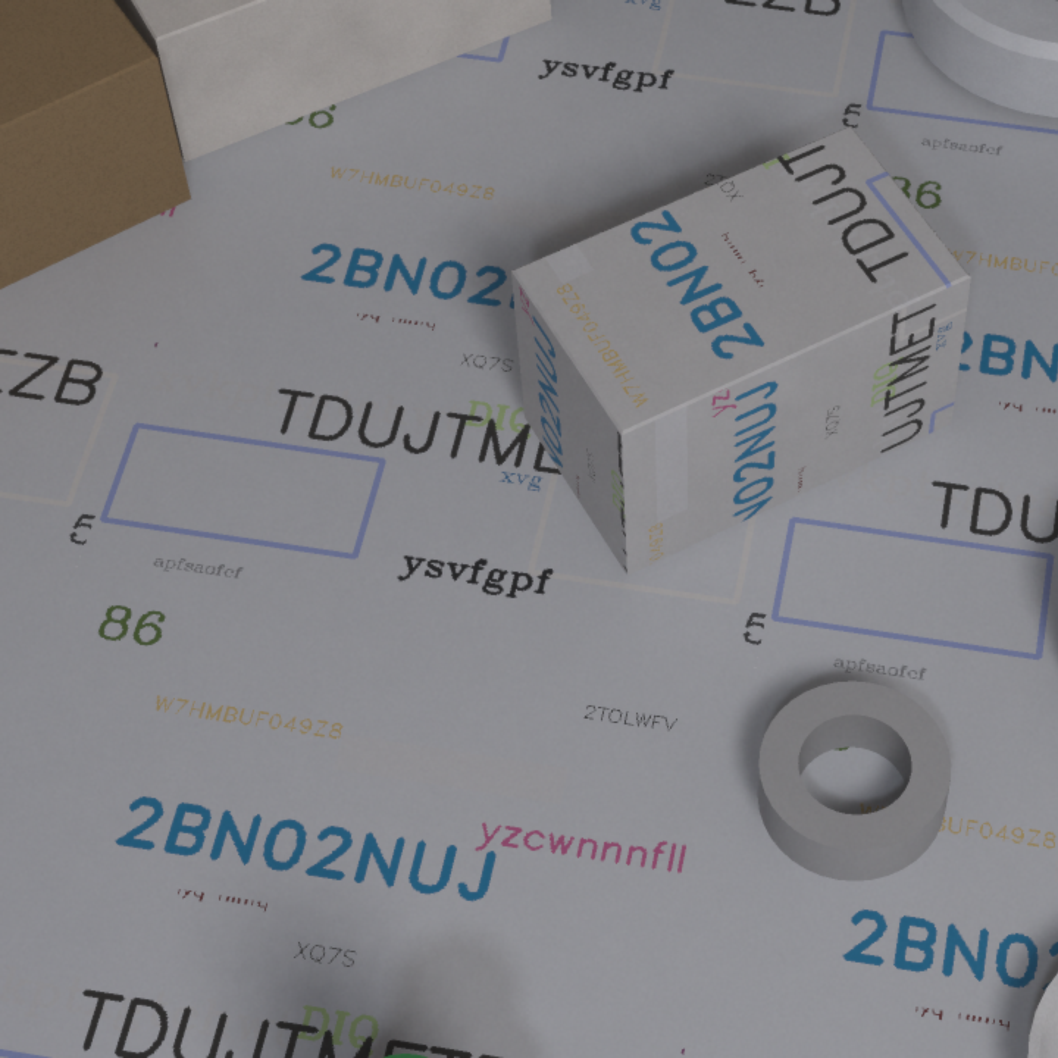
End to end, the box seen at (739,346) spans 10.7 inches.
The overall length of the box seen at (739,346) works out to 10.7 inches.
